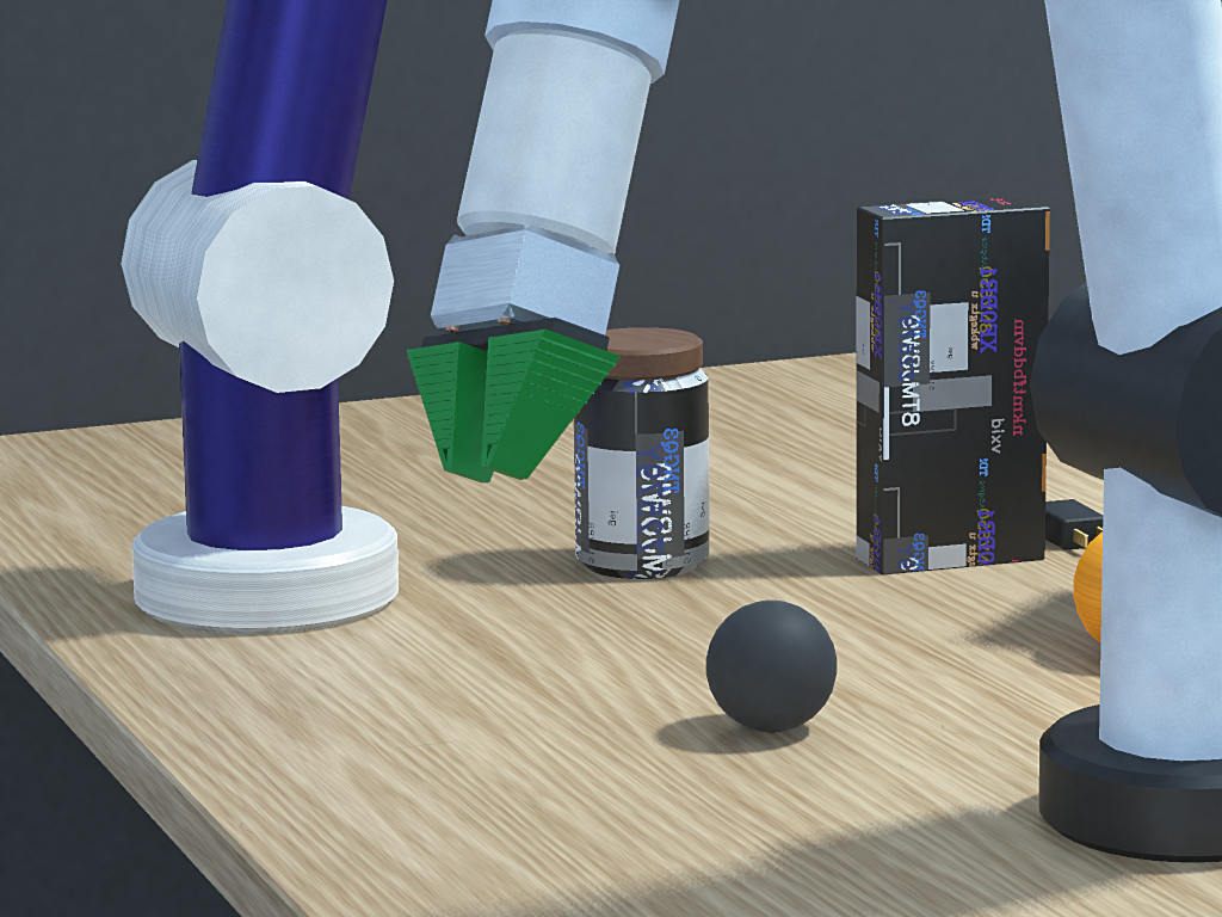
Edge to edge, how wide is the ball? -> 0.06 meters
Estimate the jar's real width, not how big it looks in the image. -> 0.07 meters
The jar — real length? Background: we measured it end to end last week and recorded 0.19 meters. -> 0.19 meters
